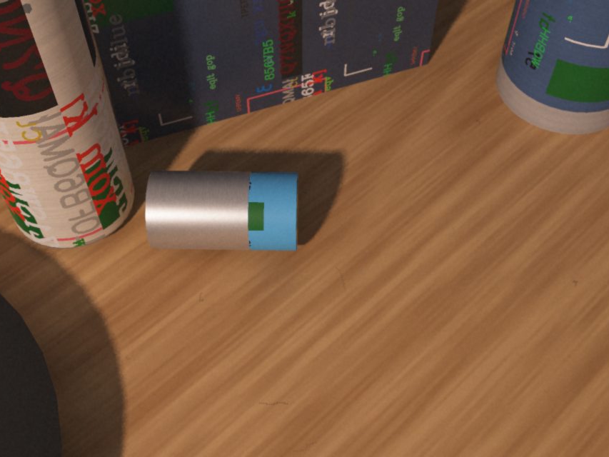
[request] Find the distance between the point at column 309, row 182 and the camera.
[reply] around 0.354m
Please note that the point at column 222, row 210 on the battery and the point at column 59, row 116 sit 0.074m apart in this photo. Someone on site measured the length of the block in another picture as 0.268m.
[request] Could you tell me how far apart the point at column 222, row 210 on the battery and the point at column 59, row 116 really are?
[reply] 0.074m
